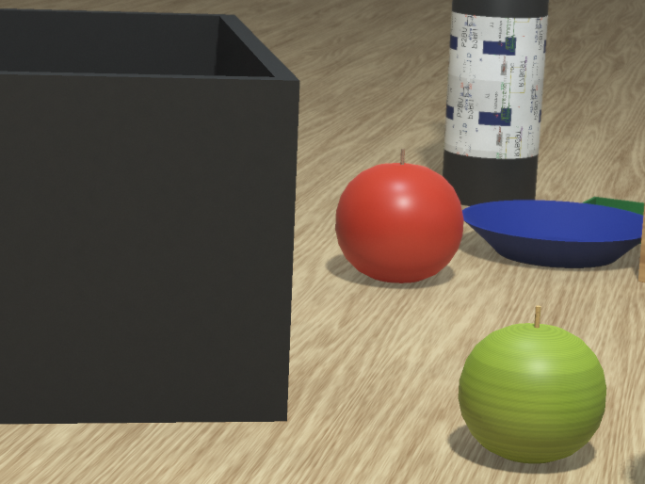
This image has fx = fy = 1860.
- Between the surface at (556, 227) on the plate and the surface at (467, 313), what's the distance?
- The distance is about 23.7 centimetres.
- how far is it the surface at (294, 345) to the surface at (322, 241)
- I get 27.3 centimetres.
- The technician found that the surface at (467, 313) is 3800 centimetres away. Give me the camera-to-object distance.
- About 114.2 centimetres, going by the photo. Is 3800 centimetres a typo?
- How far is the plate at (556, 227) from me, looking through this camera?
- 135.8 centimetres.
